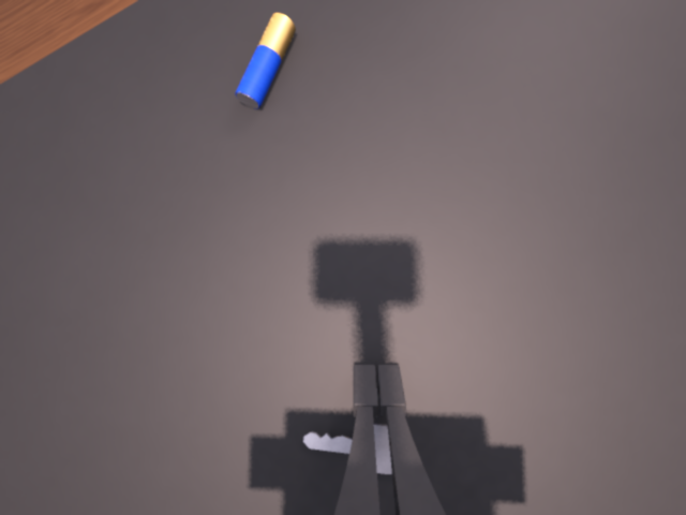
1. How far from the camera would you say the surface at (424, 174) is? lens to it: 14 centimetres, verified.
14 centimetres
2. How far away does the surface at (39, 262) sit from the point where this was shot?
15 centimetres
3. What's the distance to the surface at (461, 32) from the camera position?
15 centimetres
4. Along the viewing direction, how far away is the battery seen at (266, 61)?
14 centimetres
